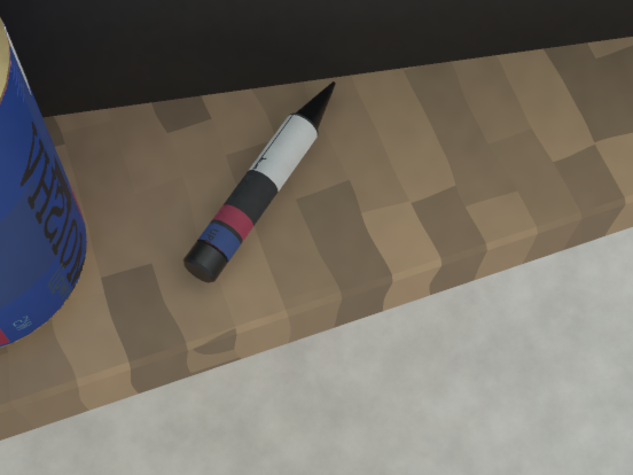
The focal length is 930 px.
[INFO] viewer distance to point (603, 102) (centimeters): 35.7
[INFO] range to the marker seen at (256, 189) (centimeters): 32.1
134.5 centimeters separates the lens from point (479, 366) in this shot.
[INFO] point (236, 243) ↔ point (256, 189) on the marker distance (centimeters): 2.1
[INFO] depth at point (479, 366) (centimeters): 134.5
